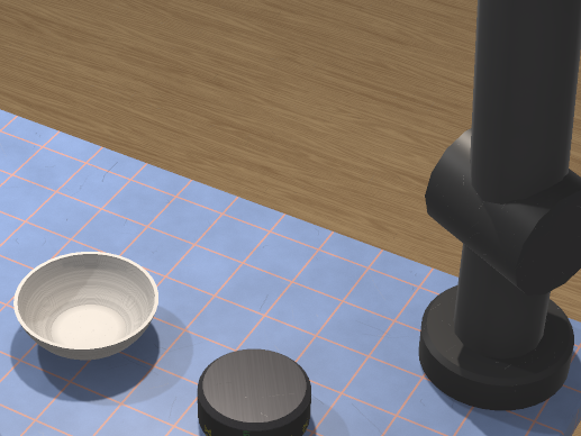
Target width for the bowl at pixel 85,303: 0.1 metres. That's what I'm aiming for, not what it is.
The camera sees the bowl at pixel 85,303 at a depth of 1.37 metres.
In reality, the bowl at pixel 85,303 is 0.11 metres wide.
